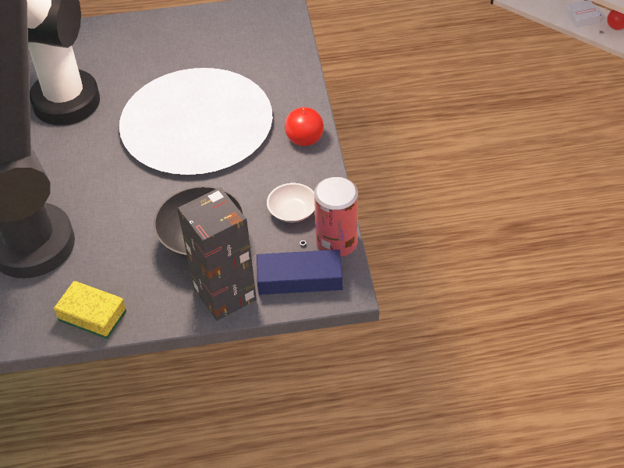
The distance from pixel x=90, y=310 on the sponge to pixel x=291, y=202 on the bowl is 0.37 m.
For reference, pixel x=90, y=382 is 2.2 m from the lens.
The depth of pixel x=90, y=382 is 2.2 m.
